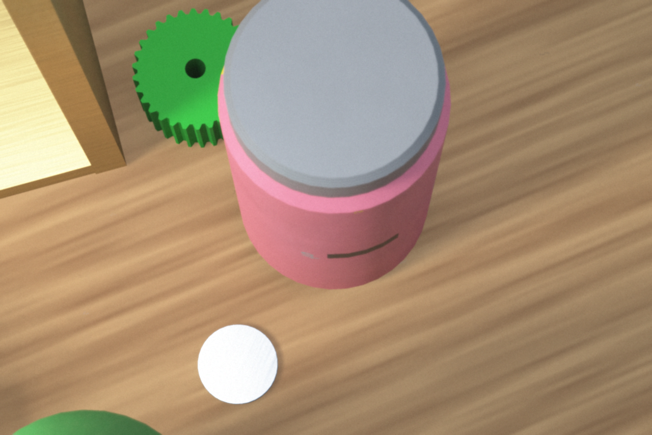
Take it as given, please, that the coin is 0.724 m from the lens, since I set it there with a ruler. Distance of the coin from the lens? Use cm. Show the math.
Depth = 72.4 cm (your figure)
So the depth is 72.4 cm.
